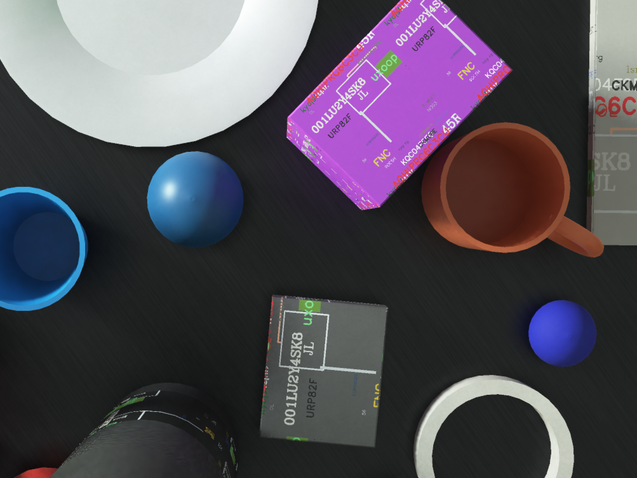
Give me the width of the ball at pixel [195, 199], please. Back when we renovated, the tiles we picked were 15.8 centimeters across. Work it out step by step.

Depth ≈ 77.8 cm
Edge pixels: (161, 165), (228, 233)
Span in pixels = √((228 - 161)² + (233 - 165)²) = 95 px
Focal length ≈ 1340 px
Actual span = depth × span in pixels / focal length = 77.8 × 95 / 1340 = 5.5 cm
